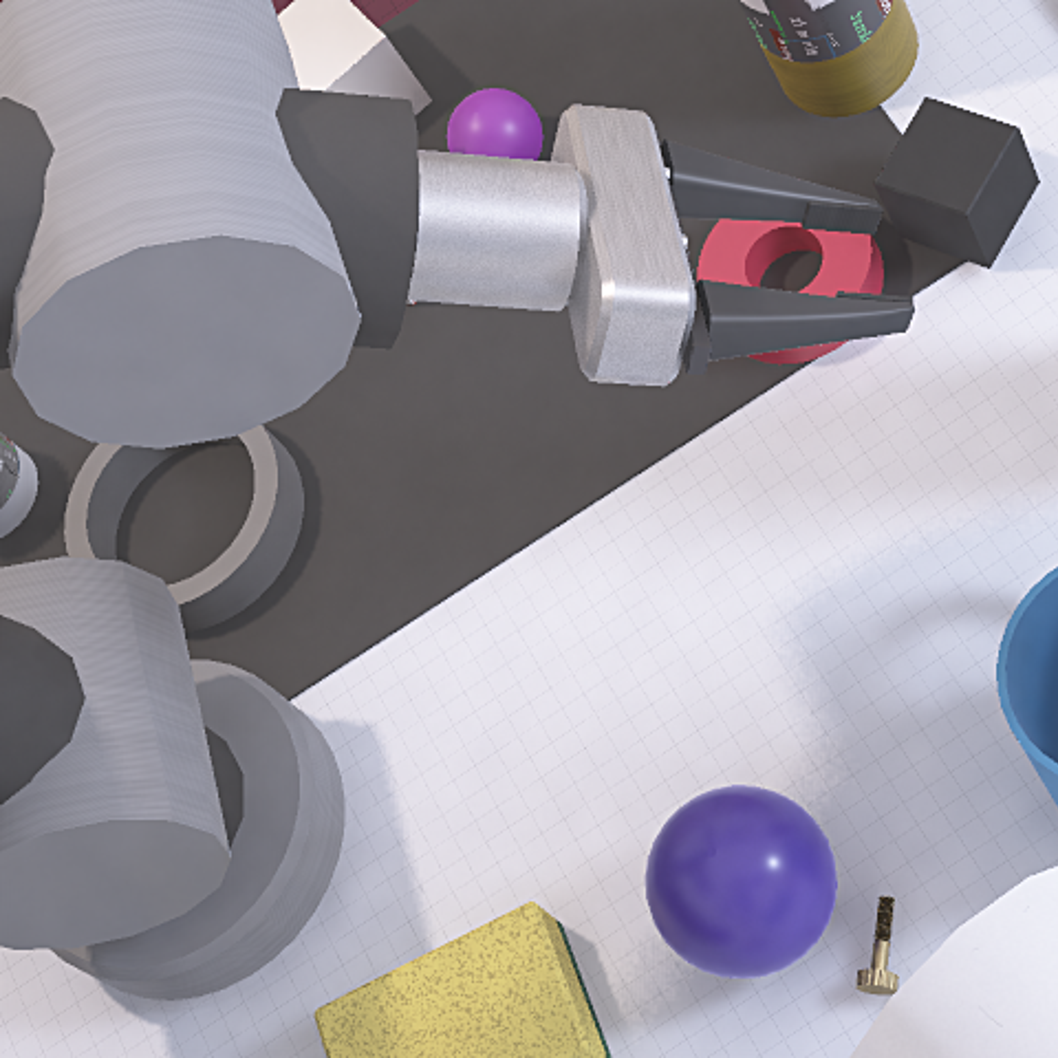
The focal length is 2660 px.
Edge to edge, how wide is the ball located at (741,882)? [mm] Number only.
64
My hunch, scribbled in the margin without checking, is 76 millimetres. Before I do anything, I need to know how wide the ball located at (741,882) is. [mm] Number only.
64
